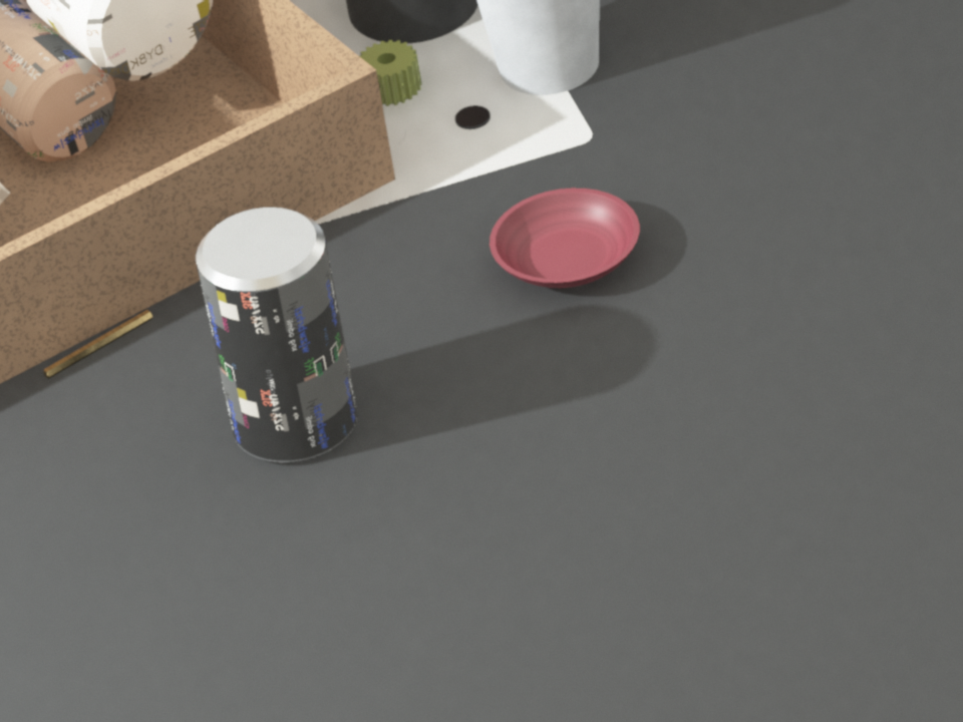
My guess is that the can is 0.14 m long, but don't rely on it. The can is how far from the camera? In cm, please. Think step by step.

Actual size: about 13.4 cm
Edge pixels: (252, 210), (303, 461)
Apparent size = sqrt((303 - 252)^2 + (461 - 210)^2) = 256 px
Focal length: about 5130 px
Depth = focal length * actual size / apparent size = 5130 * 13.4 / 256 = 268.5 cm
